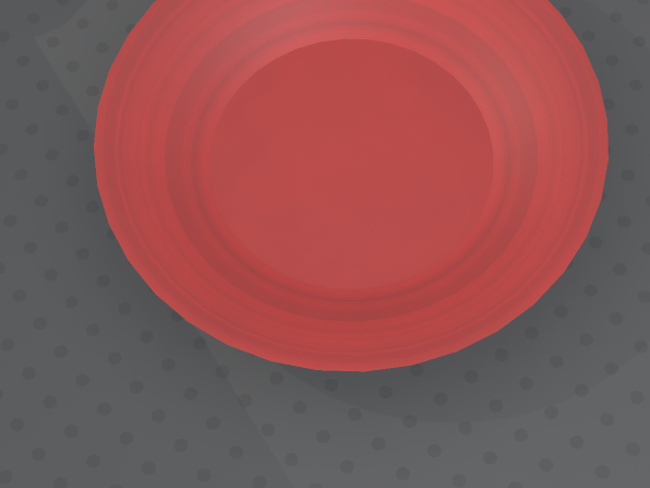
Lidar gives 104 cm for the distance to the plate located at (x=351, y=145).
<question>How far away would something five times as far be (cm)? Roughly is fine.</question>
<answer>It works out to 520 cm.</answer>
